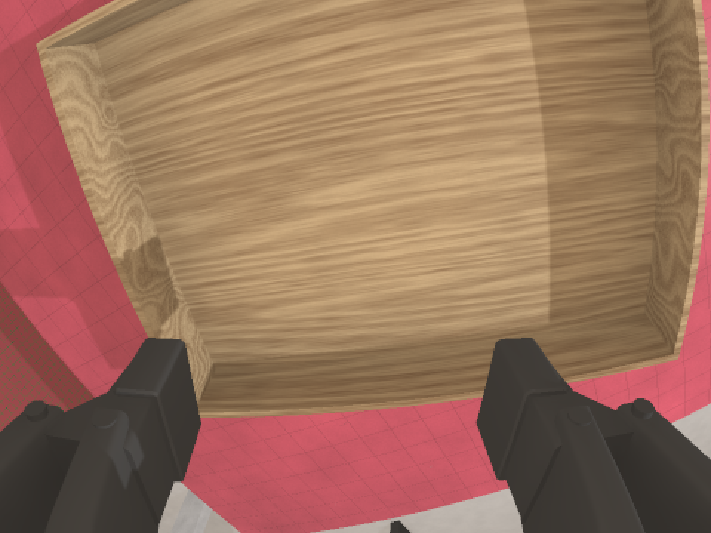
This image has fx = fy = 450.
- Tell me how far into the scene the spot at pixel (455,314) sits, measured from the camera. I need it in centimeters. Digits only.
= 17.2
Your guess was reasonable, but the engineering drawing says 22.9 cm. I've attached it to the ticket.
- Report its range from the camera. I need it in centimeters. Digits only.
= 22.9
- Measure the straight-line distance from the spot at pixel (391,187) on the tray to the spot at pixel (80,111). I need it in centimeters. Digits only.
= 14.6
